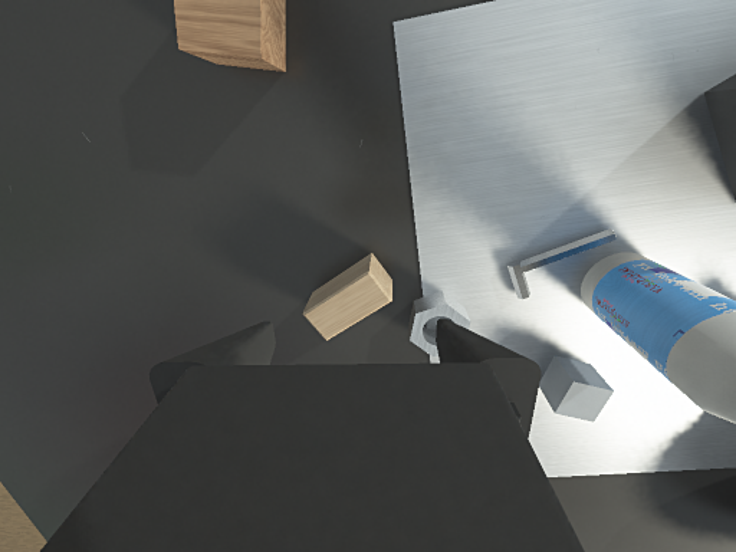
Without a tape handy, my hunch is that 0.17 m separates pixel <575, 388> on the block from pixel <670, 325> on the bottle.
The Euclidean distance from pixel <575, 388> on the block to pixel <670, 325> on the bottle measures 0.091 m.
